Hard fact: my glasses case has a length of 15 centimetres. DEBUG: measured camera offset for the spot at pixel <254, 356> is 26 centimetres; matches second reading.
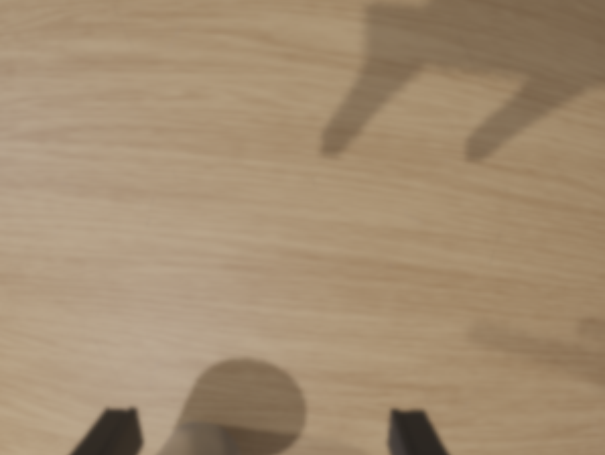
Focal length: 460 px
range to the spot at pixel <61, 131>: 24.4 centimetres.
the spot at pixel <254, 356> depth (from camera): 26 centimetres.
